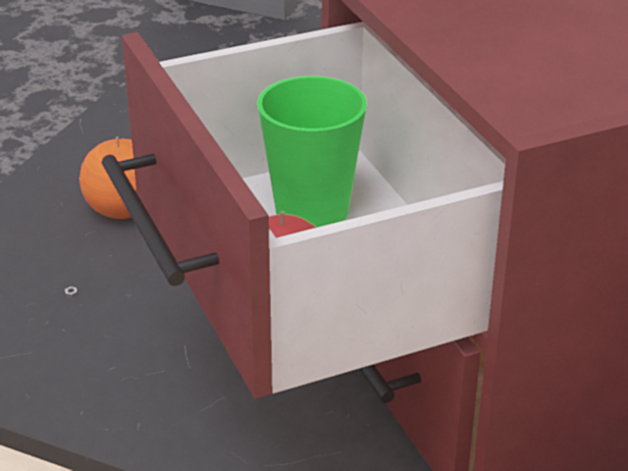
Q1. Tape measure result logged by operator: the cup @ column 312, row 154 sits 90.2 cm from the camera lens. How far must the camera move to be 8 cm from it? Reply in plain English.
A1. That would be 82.2 cm.

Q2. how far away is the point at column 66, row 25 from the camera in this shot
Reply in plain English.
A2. The distance from the camera to the point at column 66, row 25 is 321.7 cm.

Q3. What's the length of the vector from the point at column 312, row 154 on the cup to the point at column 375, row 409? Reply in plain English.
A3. The direct distance between the point at column 312, row 154 on the cup and the point at column 375, row 409 works out to 24.7 cm.

